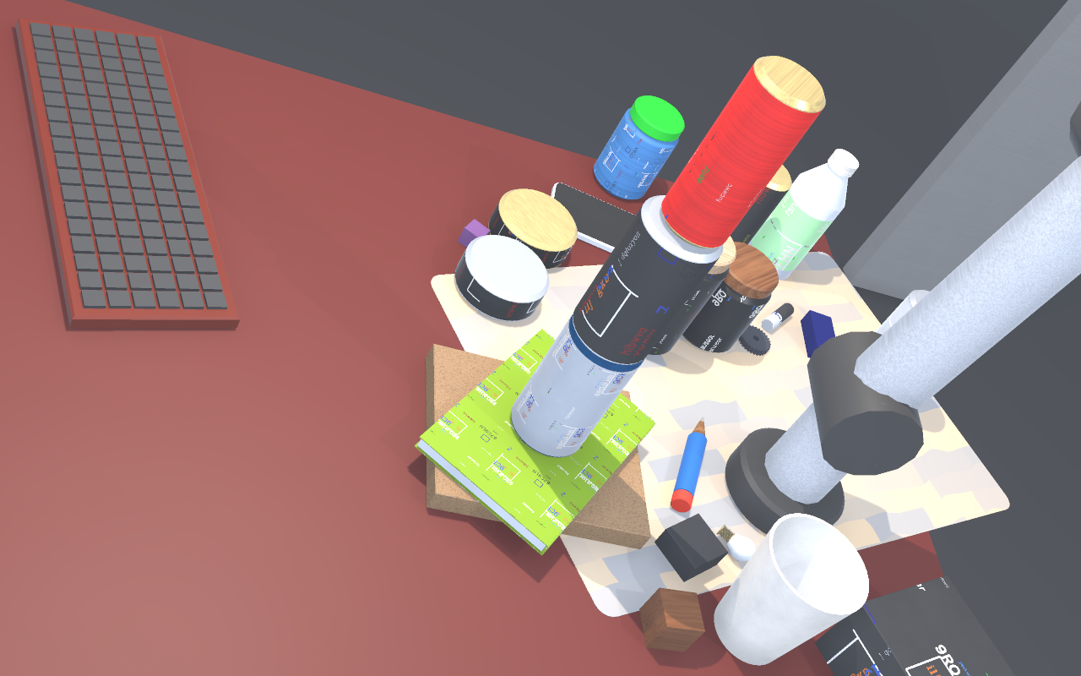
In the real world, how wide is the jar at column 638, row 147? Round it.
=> ~6 cm
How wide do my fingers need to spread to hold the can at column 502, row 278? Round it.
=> ~8 cm
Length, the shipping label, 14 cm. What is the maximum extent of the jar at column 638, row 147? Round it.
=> ~11 cm
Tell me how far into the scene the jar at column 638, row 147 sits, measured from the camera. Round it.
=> ~132 cm
